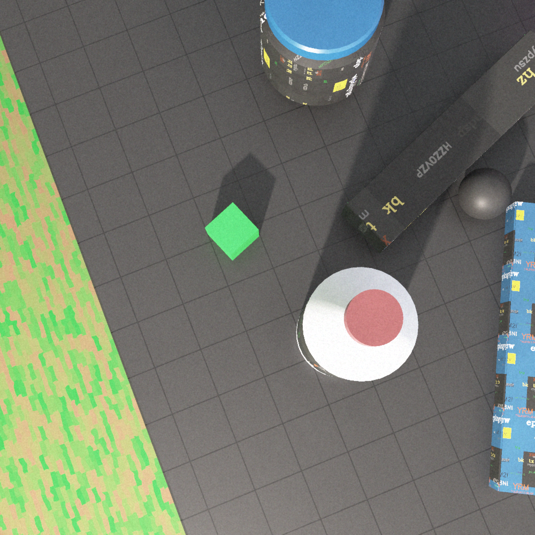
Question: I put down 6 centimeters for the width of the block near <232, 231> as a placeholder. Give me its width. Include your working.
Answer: Depth ≈ 55.0 cm
Edge pixels: (217, 244), (247, 217)
Size in the image = √((247 - 217)² + (244 - 217)²) = 40 px
Focal length ≈ 730 px
Real size = depth × size in the image / focal length = 55.0 × 40 / 730 = 3.0 cm
